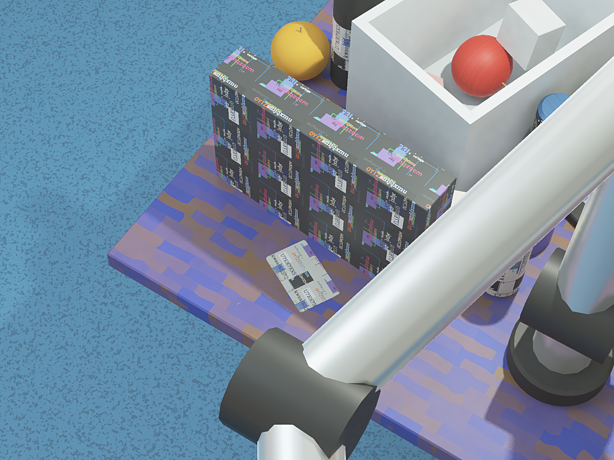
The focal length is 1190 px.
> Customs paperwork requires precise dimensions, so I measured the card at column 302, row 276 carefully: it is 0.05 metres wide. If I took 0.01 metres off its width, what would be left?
0.04 metres
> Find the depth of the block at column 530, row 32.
1.36 metres
